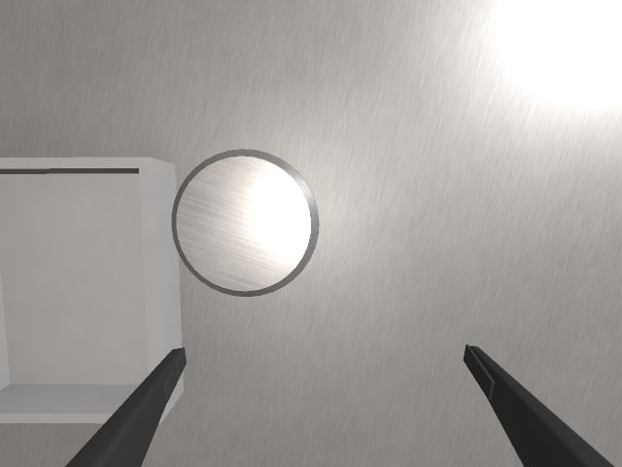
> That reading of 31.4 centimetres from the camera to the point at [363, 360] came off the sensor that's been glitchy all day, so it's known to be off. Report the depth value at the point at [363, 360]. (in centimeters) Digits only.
28.6
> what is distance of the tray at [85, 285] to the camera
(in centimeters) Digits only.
28
